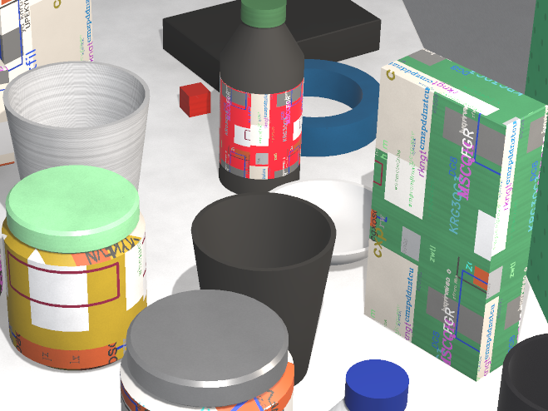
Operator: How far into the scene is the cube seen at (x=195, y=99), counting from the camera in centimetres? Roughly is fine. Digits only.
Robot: 123
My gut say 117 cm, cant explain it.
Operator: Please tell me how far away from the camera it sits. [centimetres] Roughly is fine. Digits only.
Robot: 123
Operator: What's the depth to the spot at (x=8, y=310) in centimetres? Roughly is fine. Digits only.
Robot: 98
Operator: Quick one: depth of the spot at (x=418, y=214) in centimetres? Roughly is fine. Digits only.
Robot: 96
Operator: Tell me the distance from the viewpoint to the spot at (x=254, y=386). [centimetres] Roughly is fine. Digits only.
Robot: 74
